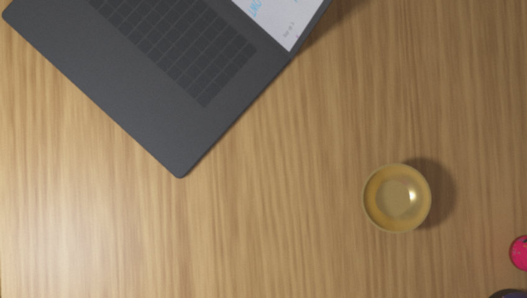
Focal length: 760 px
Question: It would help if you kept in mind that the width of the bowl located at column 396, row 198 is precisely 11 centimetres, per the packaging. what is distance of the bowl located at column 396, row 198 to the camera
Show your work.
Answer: Physical size = 11.0 cm (as stated)
Endpoints: (361, 198), (430, 198)
Size in the image = 430 - 361 = 69 px
Distance = focal length * physical size / size in the image = 760 * 11.0 / 69 = 121.2 cm
